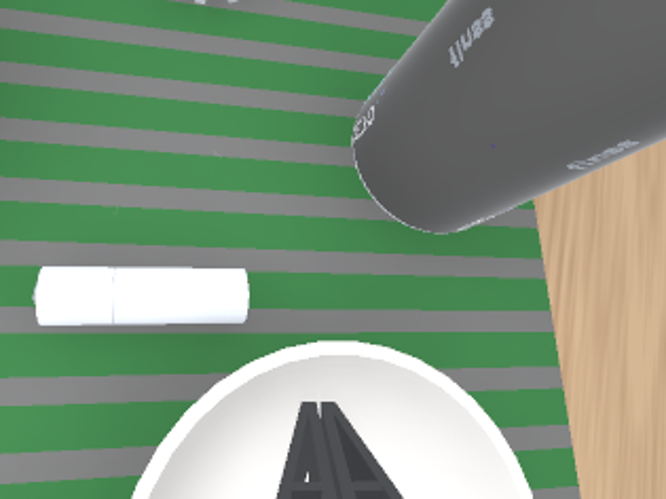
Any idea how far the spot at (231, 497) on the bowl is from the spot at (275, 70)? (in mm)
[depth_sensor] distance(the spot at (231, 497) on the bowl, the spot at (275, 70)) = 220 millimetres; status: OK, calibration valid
Straight line: 220 millimeters.
